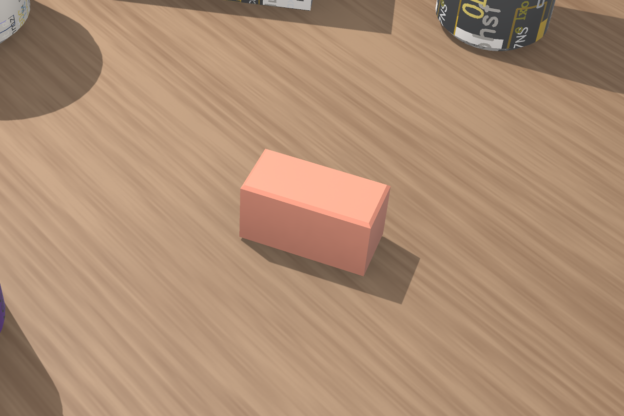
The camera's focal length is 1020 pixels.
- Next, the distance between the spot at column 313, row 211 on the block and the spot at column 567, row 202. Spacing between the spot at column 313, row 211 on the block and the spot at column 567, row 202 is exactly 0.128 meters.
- 0.128 meters
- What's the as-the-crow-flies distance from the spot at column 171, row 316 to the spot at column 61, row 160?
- 0.105 meters
